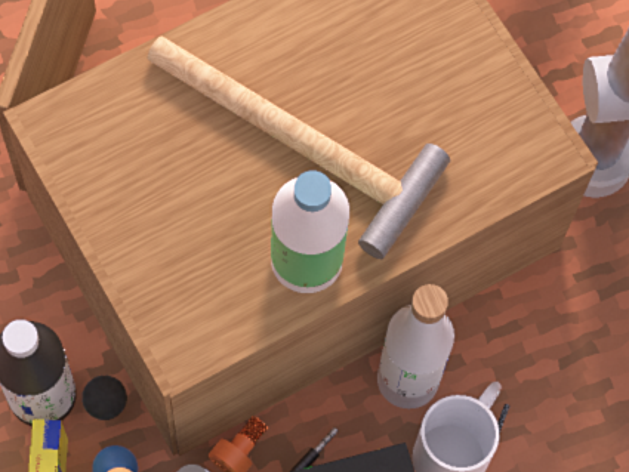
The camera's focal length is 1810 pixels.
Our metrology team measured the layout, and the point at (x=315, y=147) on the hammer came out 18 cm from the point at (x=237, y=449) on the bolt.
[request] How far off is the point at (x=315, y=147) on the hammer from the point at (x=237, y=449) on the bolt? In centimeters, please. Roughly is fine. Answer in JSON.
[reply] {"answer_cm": 18}
